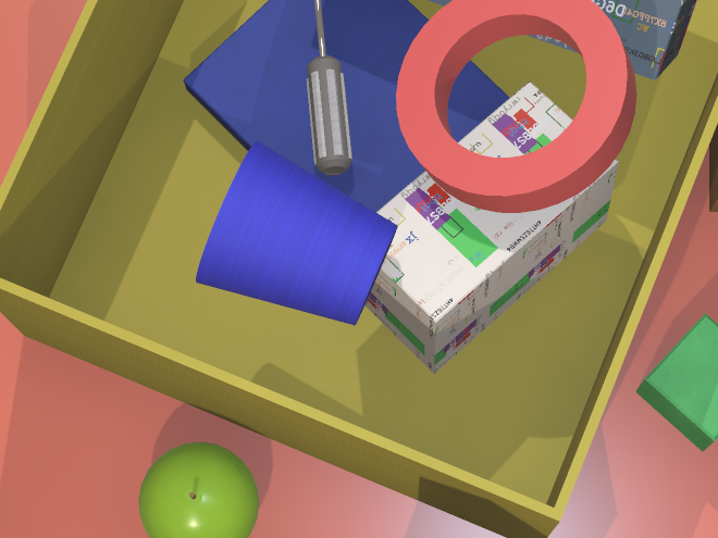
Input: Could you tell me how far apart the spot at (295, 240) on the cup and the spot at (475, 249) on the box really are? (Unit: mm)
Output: 104 mm
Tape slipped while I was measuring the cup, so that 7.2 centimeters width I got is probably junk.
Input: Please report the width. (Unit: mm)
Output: 79 mm
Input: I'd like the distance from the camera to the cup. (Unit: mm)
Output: 992 mm
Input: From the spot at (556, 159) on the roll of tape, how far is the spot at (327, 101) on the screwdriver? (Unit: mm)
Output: 165 mm
